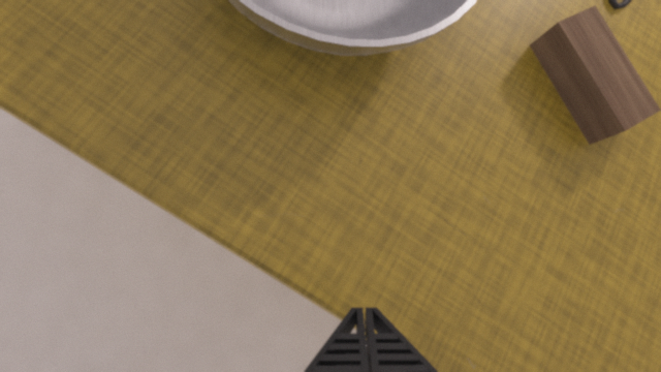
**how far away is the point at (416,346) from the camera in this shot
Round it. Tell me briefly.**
Roughly 19 cm from the viewpoint.

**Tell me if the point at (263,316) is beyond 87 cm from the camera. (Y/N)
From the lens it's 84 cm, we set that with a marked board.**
N

